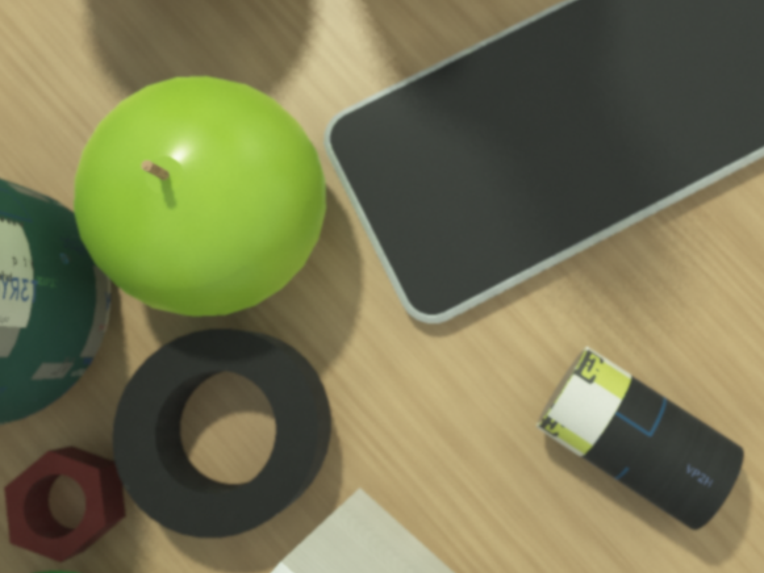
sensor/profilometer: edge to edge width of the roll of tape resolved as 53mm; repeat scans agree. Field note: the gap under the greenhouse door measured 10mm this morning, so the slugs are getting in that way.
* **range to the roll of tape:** 223mm.
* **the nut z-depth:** 228mm.
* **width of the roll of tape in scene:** 53mm.
